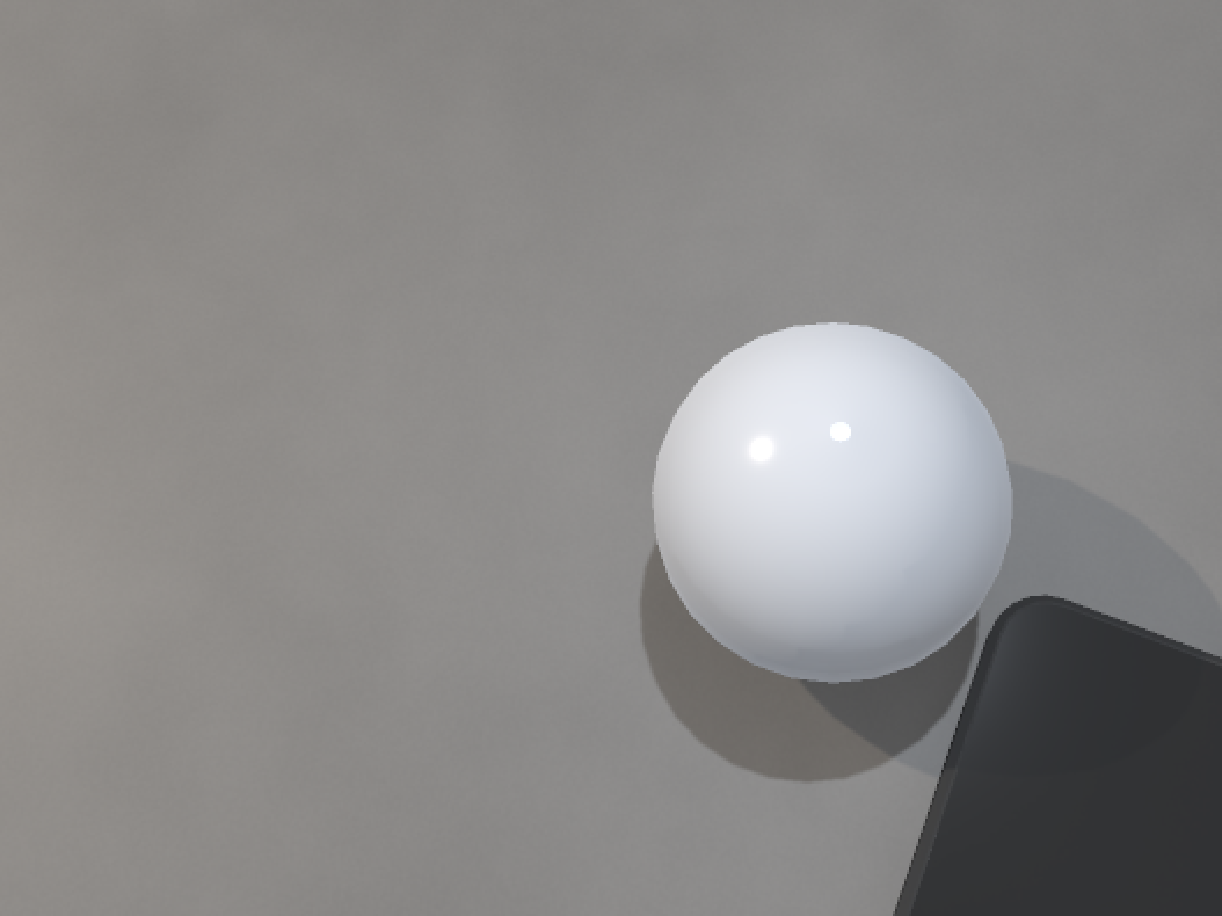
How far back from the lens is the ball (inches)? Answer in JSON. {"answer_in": 7.9}
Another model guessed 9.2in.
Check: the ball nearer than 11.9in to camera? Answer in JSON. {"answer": true}
